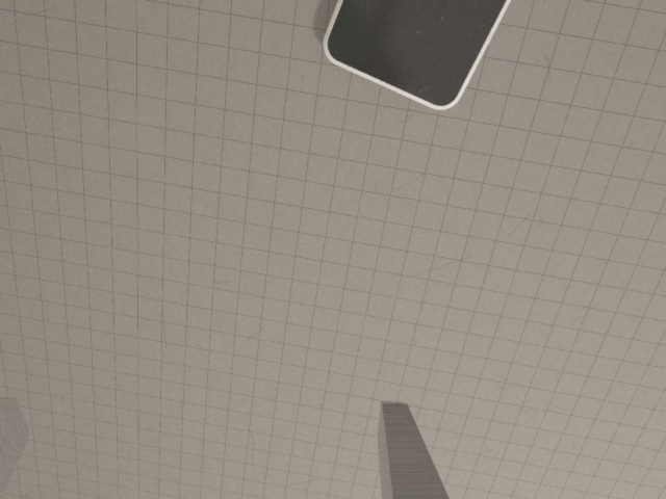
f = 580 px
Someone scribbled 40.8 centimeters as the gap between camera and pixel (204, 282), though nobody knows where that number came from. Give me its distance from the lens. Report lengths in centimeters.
33.5 centimeters
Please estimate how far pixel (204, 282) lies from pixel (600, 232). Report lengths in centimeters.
21.9 centimeters
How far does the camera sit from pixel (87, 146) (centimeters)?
30.5 centimeters
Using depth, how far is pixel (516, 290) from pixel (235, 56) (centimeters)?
19.3 centimeters
